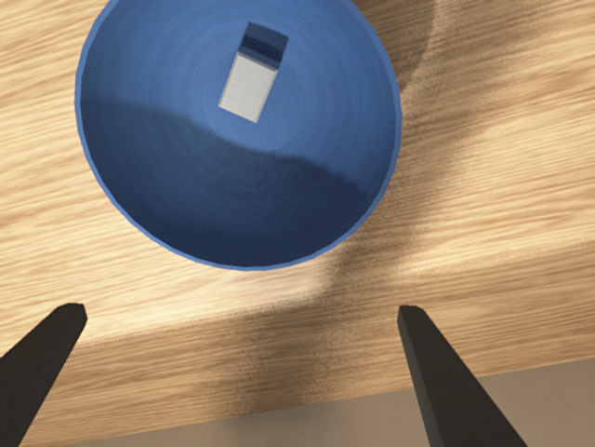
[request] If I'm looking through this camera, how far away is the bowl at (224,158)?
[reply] 30.9 cm
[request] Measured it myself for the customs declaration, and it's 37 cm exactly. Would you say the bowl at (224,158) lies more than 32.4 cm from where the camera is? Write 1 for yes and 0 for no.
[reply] 1
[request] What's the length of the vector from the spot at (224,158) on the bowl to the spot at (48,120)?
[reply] 14.5 cm
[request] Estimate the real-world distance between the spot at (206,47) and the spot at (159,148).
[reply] 8.2 cm
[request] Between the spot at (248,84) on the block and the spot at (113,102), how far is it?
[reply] 9.2 cm
